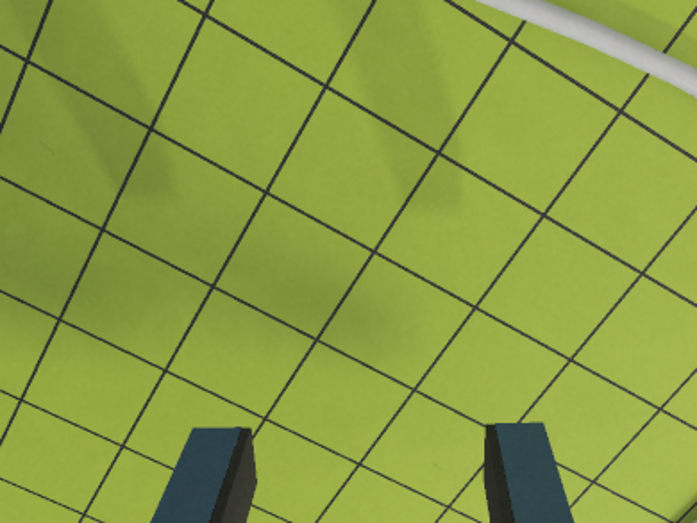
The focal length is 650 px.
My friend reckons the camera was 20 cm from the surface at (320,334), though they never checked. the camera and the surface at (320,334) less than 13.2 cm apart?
No.

